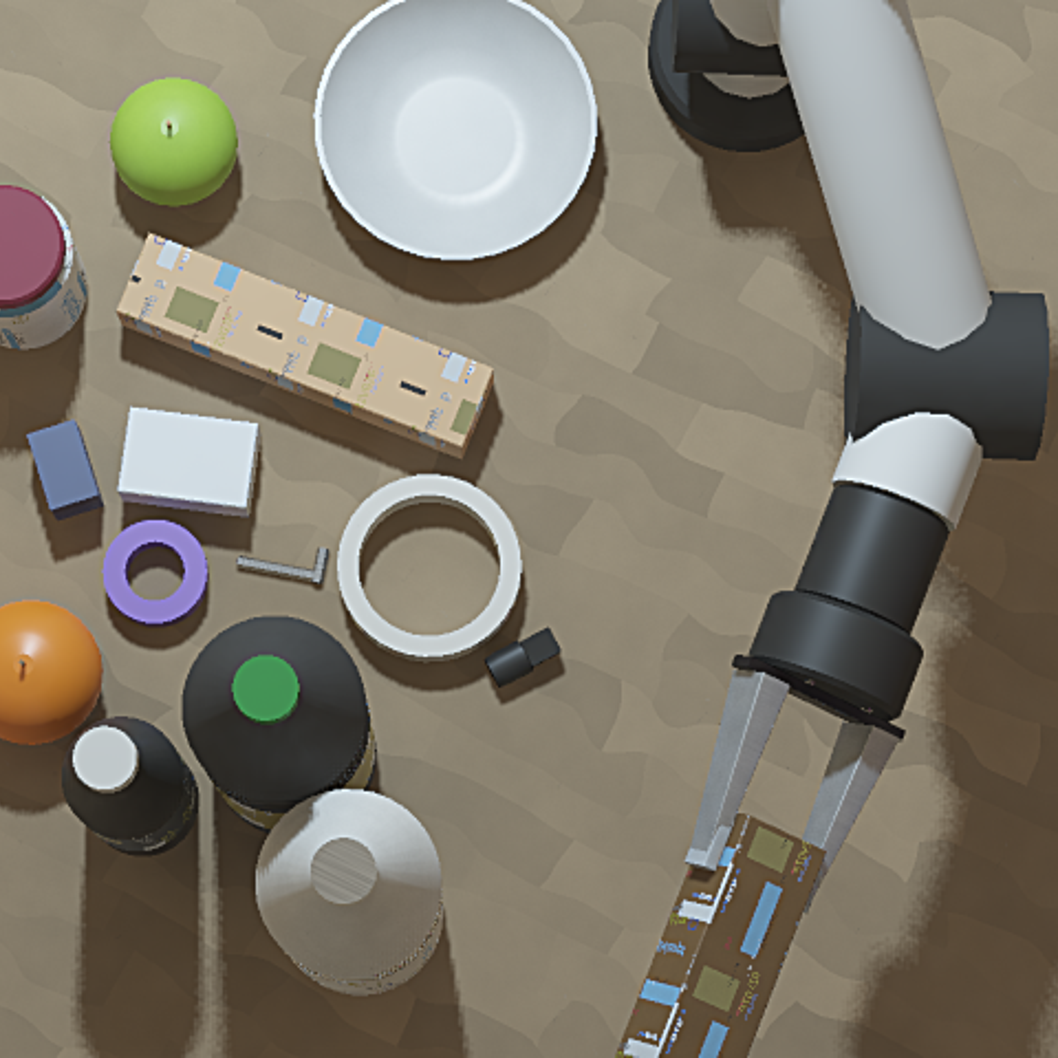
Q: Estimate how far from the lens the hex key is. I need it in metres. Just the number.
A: 2.11
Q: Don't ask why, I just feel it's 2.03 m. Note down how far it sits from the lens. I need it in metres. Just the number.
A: 2.11
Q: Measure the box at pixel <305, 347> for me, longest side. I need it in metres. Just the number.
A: 0.2
